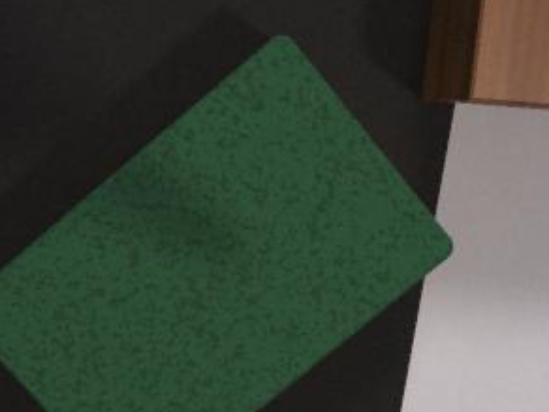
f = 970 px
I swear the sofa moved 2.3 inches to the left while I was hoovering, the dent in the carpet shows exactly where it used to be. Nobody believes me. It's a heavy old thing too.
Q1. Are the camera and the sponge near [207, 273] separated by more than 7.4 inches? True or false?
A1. true

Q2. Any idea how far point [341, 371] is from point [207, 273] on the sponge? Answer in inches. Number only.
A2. 2.6

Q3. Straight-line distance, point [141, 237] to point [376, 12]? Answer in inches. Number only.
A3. 3.7

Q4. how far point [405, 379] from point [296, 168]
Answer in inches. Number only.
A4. 3.3

